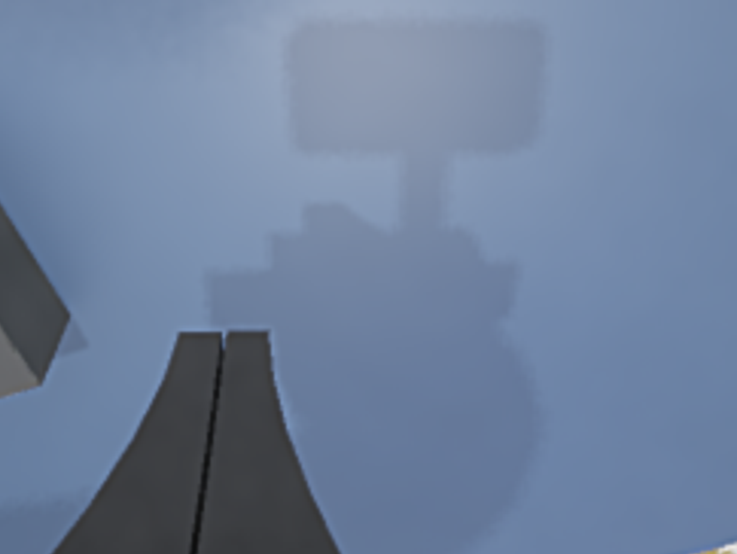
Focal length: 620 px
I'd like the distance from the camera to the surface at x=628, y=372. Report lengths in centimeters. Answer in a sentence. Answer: The distance between the lens and the surface at x=628, y=372 is 31.7 centimetres.
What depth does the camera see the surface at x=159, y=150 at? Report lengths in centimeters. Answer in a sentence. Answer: Relative to the camera, the surface at x=159, y=150 sits at a depth of 21.4 centimetres.
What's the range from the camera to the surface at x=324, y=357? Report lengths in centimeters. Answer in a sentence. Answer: Along the camera's viewing axis, the surface at x=324, y=357 is 28.4 centimetres out.
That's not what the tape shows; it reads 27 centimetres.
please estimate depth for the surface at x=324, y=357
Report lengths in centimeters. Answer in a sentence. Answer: The camera is separated from the surface at x=324, y=357 by 27 centimetres.
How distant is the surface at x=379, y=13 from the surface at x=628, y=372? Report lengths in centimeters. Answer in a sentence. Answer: Measured point to point, the surface at x=628, y=372 and the surface at x=379, y=13 are 20 centimetres apart.
